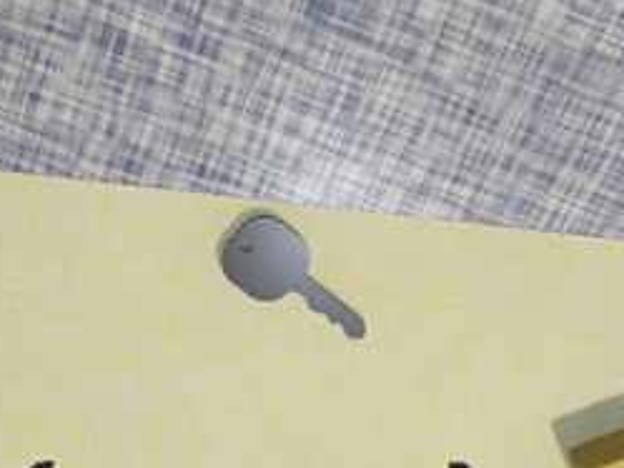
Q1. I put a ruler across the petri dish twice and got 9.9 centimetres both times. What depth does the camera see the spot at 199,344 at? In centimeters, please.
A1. 21.9

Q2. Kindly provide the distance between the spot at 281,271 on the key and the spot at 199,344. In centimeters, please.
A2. 3.8

